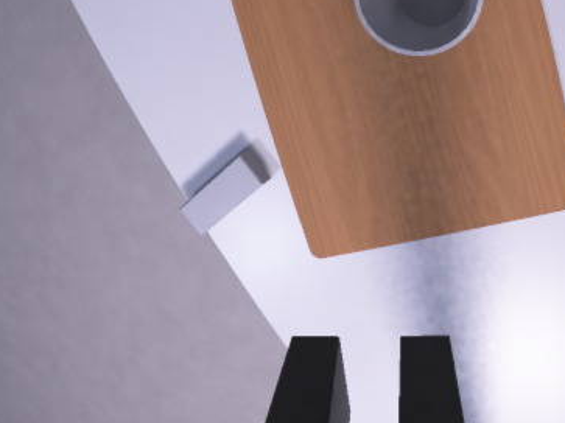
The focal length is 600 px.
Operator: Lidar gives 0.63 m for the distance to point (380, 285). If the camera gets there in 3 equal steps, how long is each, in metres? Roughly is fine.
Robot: 0.21
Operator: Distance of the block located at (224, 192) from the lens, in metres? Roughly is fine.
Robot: 0.62
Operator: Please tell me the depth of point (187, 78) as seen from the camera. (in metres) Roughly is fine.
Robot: 0.62
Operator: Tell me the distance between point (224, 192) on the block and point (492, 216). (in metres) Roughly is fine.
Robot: 0.27
